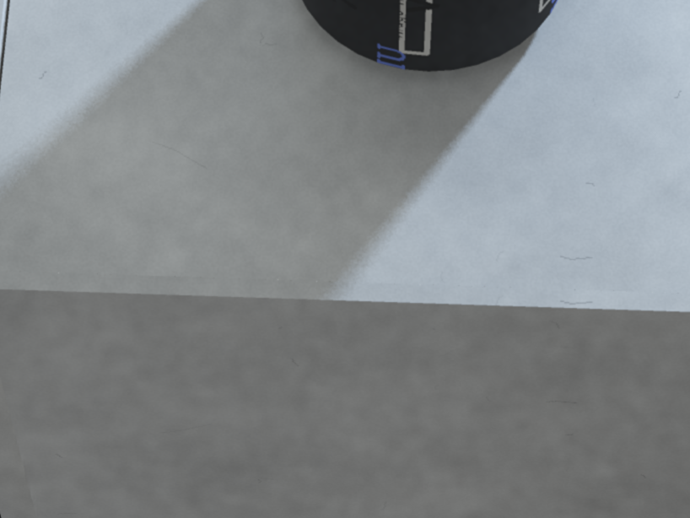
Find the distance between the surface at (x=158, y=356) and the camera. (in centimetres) 89.8 cm.
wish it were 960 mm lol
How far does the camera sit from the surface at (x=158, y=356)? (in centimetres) 89.8 cm.
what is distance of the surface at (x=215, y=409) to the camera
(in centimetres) 93.3 cm.
